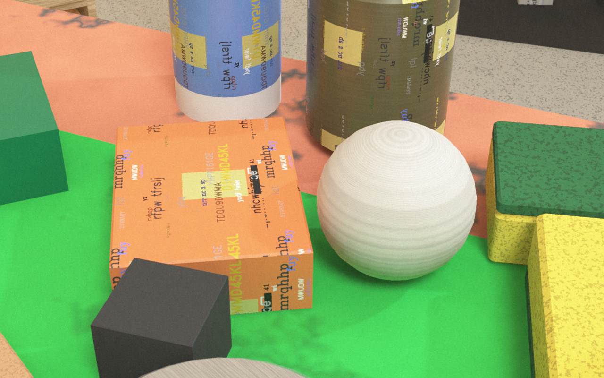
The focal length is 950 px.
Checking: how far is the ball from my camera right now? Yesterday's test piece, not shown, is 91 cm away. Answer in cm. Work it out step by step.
Physical size ~ 5.5 cm
Endpoints: (339, 256), (452, 144)
Size in the image = sqrt((452 - 339)**2 + (256 - 144)**2) = 159 px
Distance = focal length * physical size / size in the image = 950 * 5.5 / 159 = 32.9 cm
